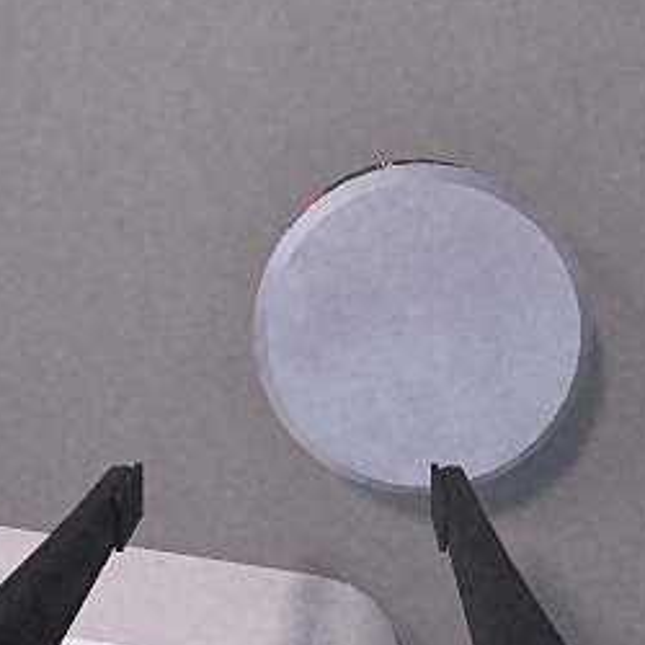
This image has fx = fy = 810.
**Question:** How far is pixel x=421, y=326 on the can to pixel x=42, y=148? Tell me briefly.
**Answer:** Estimated: 118 millimeters.

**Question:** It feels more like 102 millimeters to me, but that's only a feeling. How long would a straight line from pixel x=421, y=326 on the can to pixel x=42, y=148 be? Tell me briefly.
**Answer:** About 118 millimeters.

